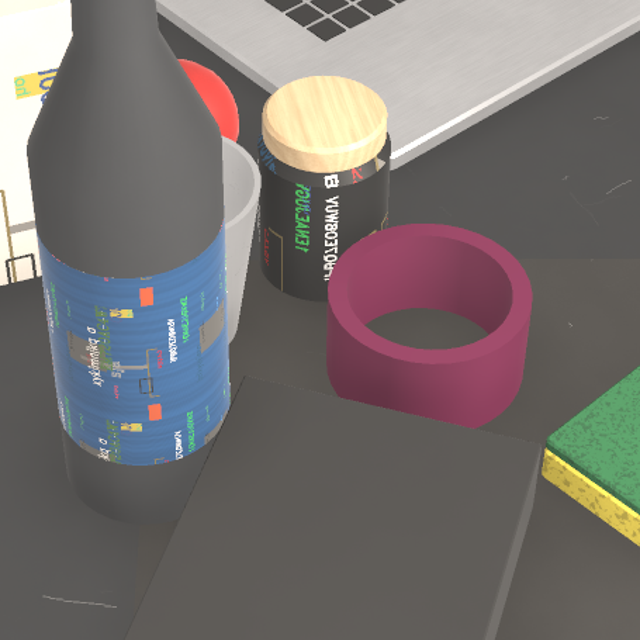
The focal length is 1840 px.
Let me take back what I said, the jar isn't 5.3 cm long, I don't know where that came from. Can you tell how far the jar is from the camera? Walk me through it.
True size ≈ 11.0 cm
Opposite edges: (324, 76), (324, 301)
Size in the image = 301 - 76 = 225 px
Distance from the camera = focal length * true size / size in the image = 1840 * 11.0 / 225 = 90.0 cm
